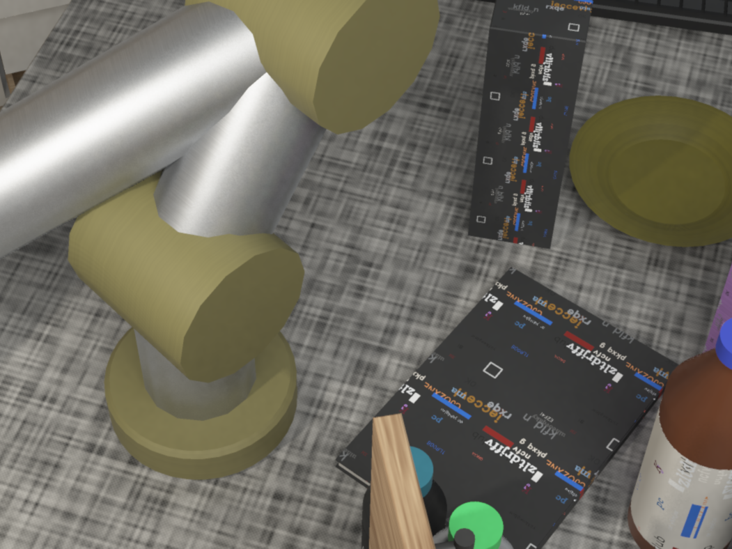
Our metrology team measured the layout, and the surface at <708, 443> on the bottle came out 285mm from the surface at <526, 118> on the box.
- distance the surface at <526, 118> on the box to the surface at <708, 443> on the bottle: 285mm
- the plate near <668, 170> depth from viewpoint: 1203mm
